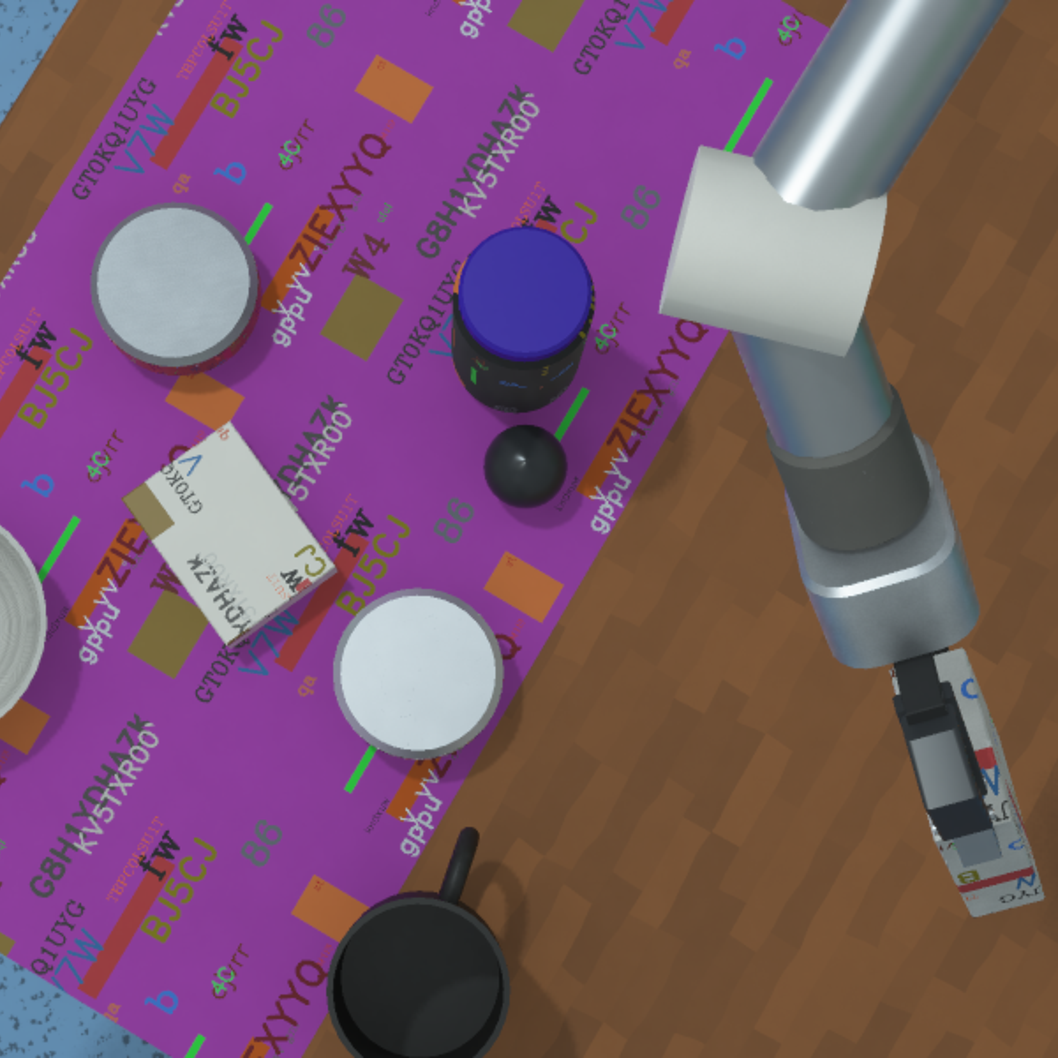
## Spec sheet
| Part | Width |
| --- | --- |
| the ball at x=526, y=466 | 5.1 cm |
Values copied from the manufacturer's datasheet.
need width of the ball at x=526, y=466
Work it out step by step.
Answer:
Real size ≈ 5.1 cm (as stated)
There's nothing to calculate: the width is 5.1 cm.
